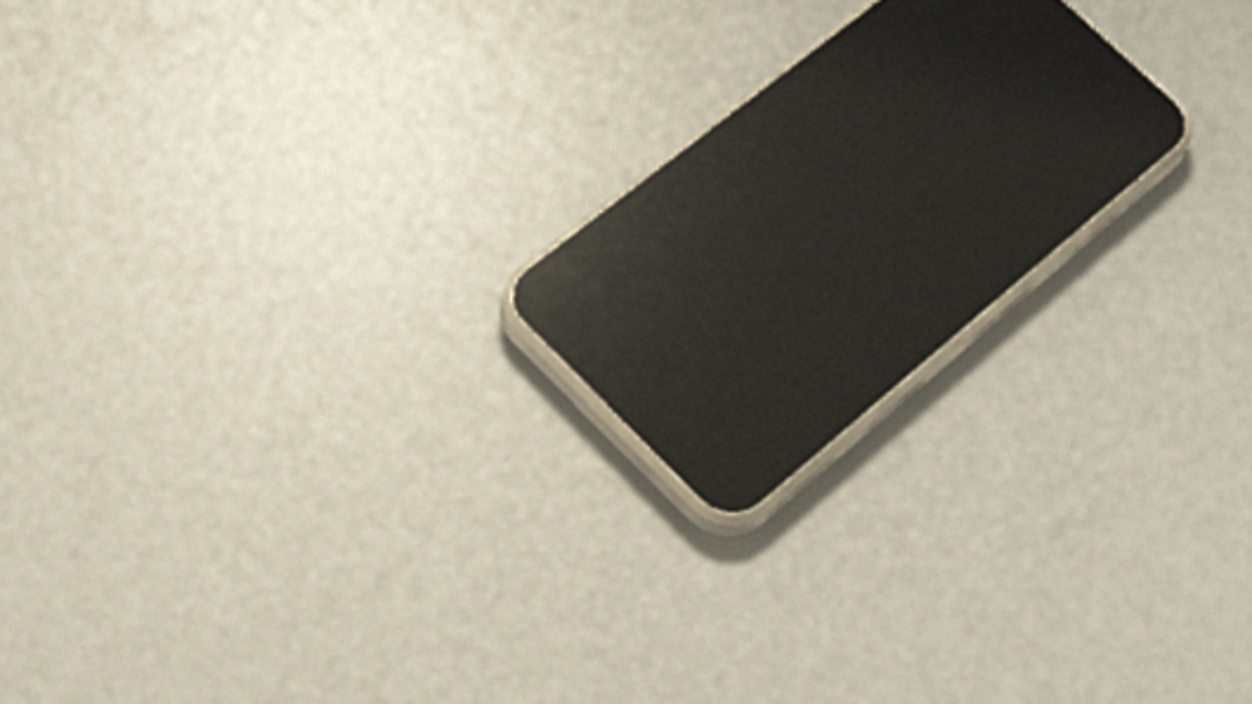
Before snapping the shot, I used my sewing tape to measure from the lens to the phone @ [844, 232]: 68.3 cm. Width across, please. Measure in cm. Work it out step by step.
Distance = 68.3 cm (your figure)
Edges: (740, 98), (959, 352)
Size in the image = sqrt((959 - 740)^2 + (352 - 98)^2) = 335 px
Focal length: about 3320 px
Real size = distance * size in the image / focal length = 68.3 * 335 / 3320 = 6.9 cm
